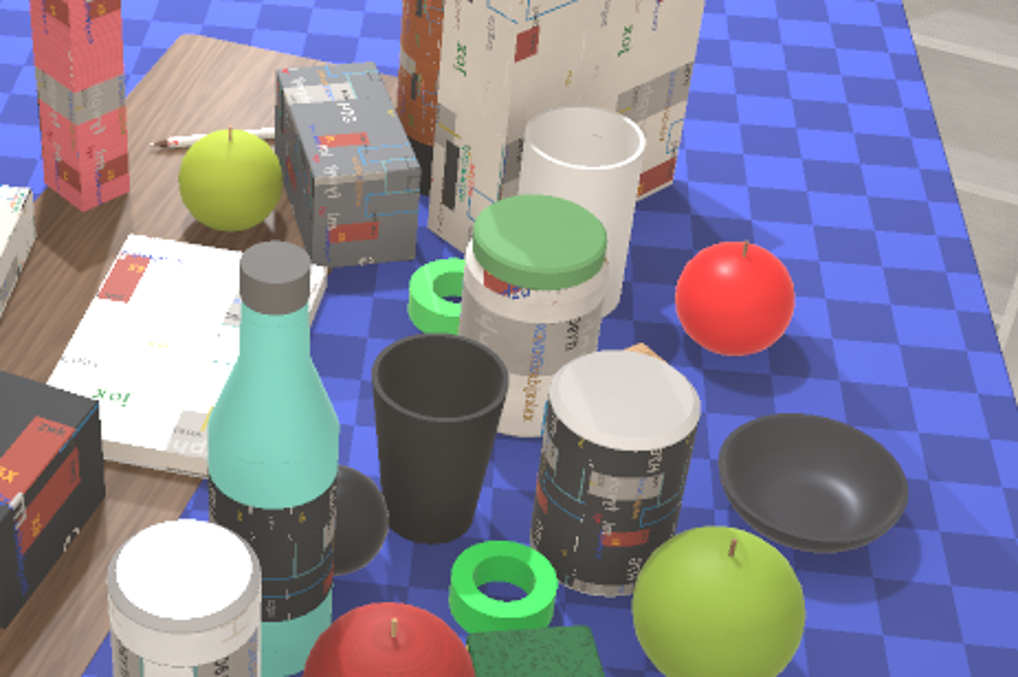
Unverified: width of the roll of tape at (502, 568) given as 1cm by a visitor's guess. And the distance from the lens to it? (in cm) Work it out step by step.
Actual size ≈ 5.2 cm
Endpoints: (451, 586), (555, 586)
Apparent size = 555 - 451 = 104 px
Focal length ≈ 1810 px
Depth = focal length × actual size / apparent size = 1810 × 5.2 / 104 = 90.5 cm
